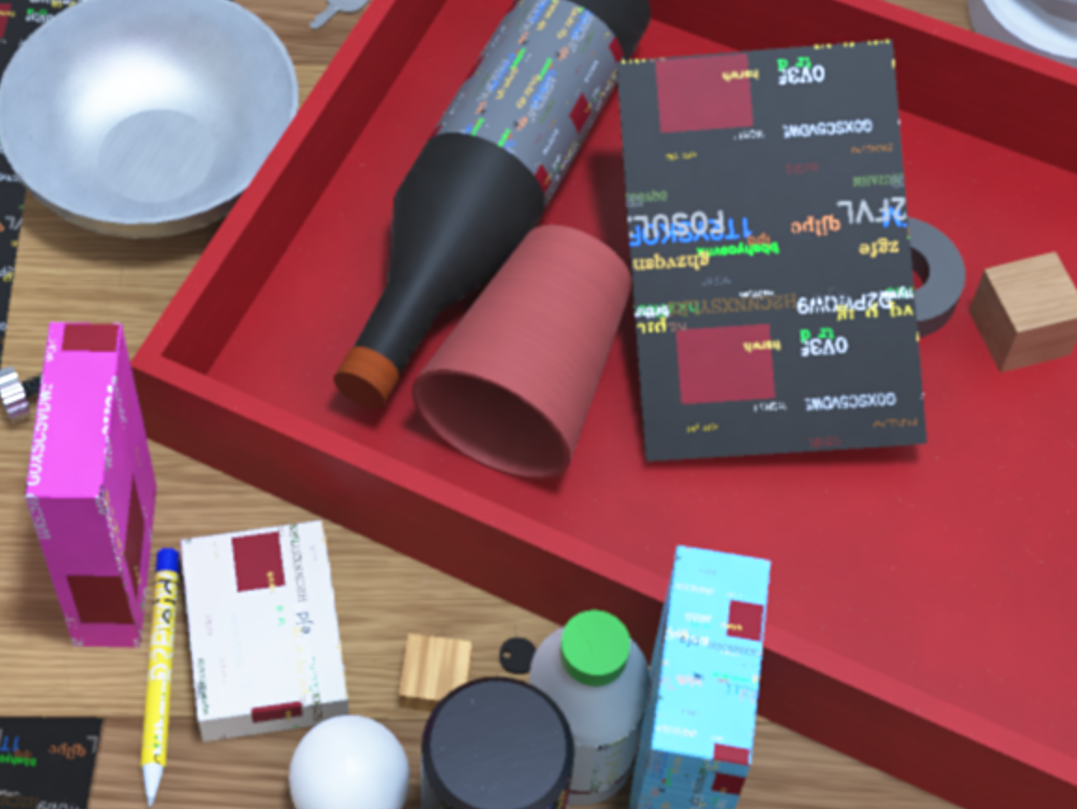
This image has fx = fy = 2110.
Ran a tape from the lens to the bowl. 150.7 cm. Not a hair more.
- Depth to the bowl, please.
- The depth is 150.7 cm.
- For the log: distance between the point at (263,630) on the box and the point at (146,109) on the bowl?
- Straight line: 42.7 cm.
